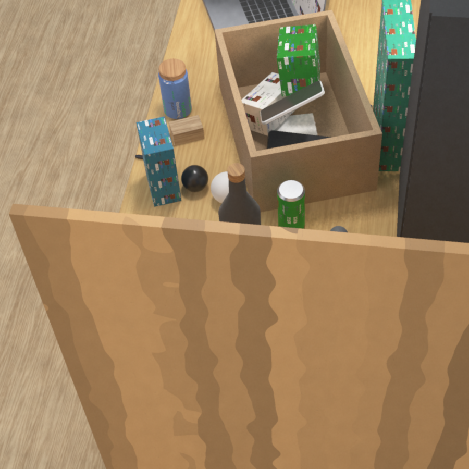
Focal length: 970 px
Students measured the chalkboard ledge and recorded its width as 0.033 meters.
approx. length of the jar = 0.14 meters
